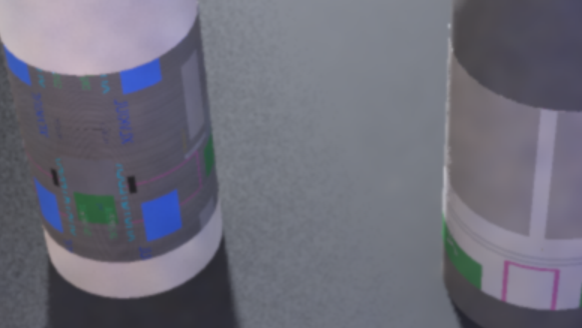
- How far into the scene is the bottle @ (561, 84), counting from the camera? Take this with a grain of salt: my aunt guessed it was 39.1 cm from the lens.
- Around 34.9 cm
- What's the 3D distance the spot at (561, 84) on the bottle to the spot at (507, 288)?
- Around 7.6 cm
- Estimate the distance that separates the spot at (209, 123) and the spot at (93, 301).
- Around 6.3 cm
